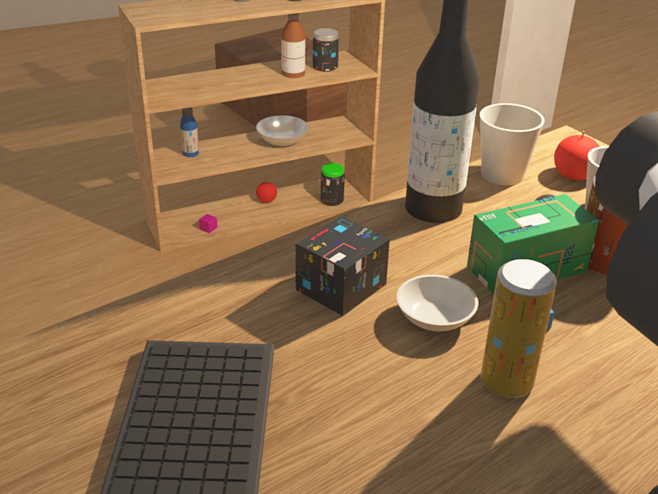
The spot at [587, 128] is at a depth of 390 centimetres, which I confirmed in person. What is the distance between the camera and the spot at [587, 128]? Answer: The distance from the camera to the spot at [587, 128] is 390 centimetres.
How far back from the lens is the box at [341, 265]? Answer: The depth of the box at [341, 265] is 112.2 centimetres.
